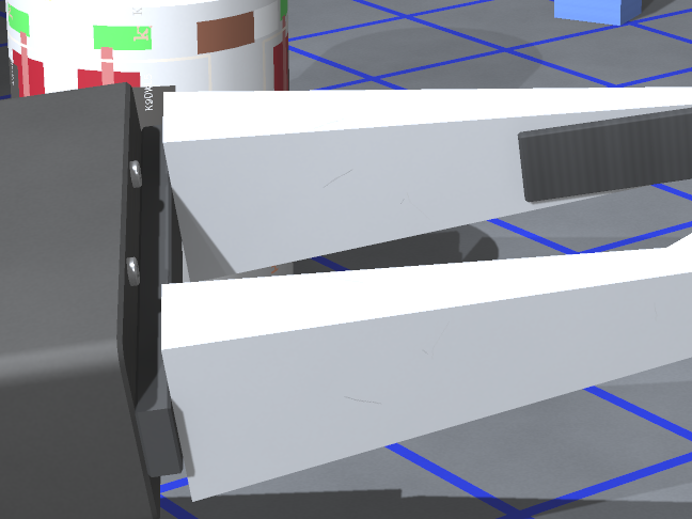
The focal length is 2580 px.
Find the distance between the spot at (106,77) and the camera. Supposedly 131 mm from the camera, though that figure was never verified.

about 602 mm

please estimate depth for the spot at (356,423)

about 438 mm

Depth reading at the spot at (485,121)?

about 484 mm

